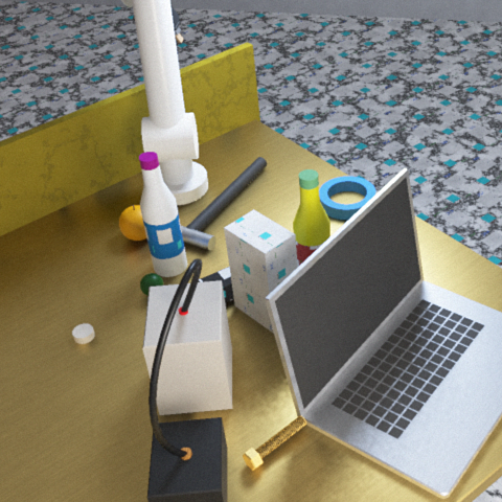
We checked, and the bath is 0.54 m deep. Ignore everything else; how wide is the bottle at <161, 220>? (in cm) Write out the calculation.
Distance: about 136.5 cm
Edges: (142, 217), (177, 210)
Size in the image = sqrt((177 - 142)^2 + (217 - 210)^2) = 36 px
Focal length: about 820 px
Physical size = distance * size in the image / focal length = 136.5 * 36 / 820 = 6.0 cm
